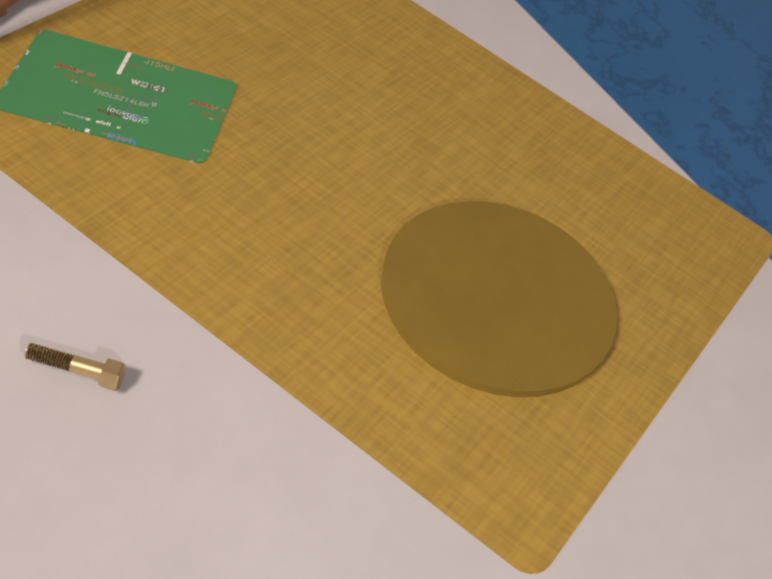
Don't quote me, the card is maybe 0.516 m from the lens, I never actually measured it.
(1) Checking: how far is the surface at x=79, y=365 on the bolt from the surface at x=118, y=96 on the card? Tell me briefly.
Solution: 0.141 m or so.
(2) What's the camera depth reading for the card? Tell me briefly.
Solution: Approximately 0.456 m.
